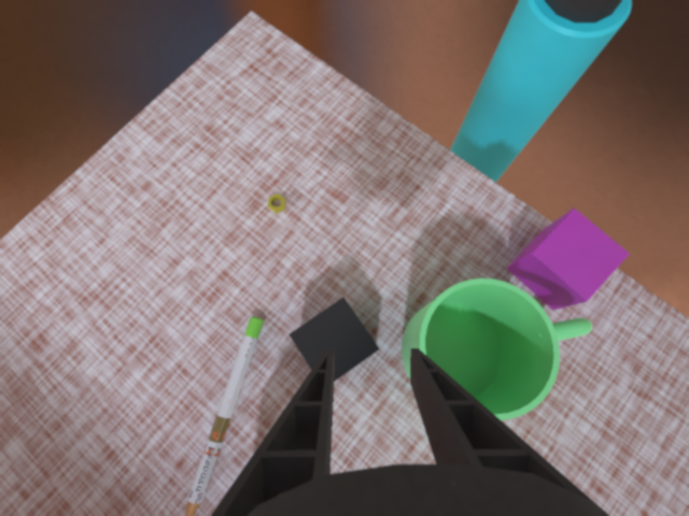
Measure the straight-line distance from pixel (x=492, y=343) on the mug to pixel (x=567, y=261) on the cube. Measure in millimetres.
76 millimeters

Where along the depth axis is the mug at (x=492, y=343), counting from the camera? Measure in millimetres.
286 millimeters

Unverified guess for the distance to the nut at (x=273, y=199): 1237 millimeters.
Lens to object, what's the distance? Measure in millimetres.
317 millimeters

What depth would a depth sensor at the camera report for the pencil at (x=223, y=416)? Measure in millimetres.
271 millimeters

